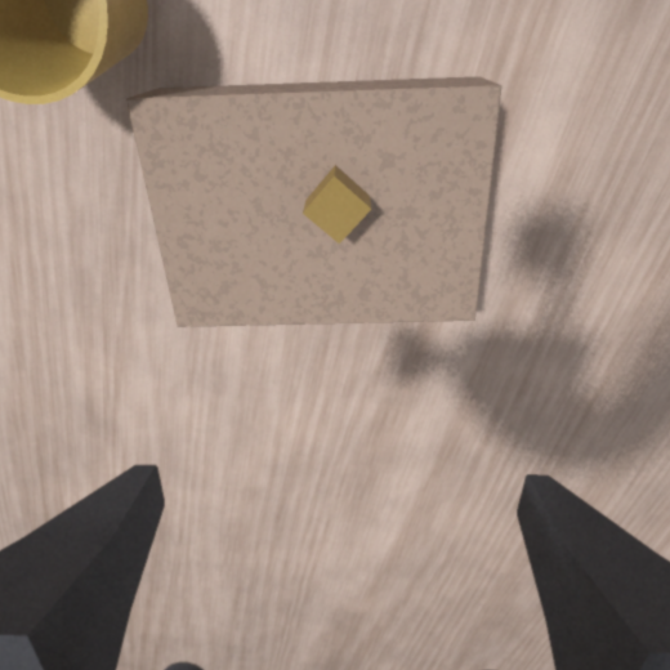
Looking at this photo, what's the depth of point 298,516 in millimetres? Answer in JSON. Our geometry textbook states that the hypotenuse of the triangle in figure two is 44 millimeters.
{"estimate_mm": 441}

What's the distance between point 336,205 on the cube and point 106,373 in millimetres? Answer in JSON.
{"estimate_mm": 228}

